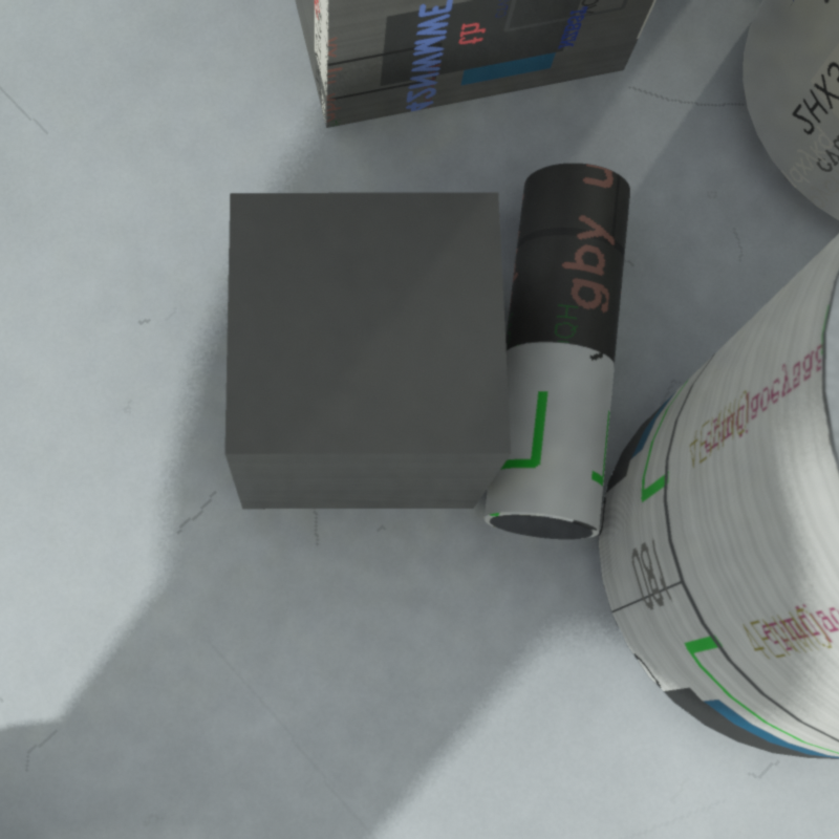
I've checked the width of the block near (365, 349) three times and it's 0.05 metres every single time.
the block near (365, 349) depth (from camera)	0.21 metres
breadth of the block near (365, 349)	0.05 metres
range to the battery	0.24 metres
